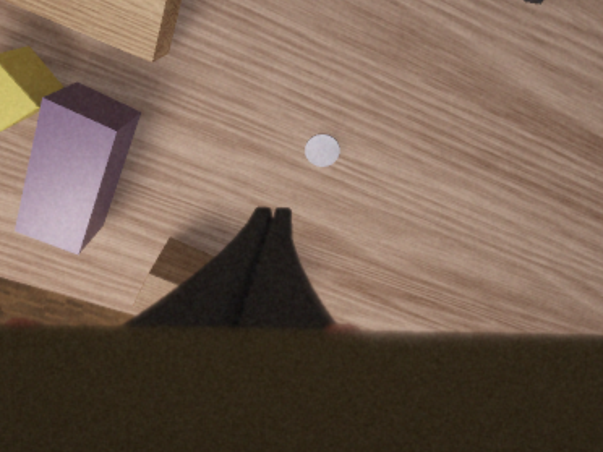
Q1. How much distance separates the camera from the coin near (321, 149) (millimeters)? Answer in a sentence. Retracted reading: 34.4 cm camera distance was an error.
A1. It's 295 millimeters away.

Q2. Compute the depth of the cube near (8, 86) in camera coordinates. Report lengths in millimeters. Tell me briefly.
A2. Around 251 millimeters.

